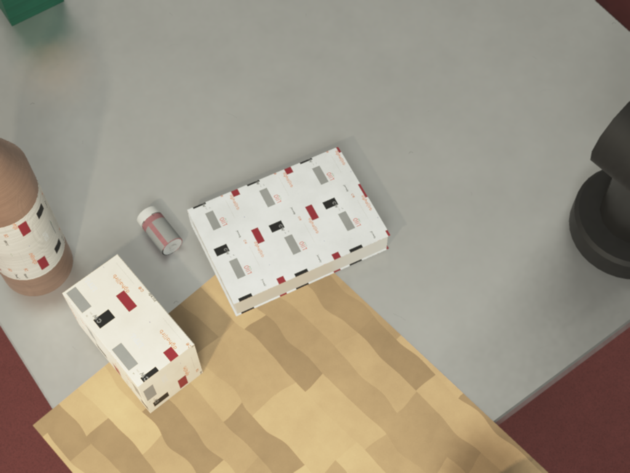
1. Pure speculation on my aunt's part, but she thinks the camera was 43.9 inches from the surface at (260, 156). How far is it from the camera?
45.8 inches
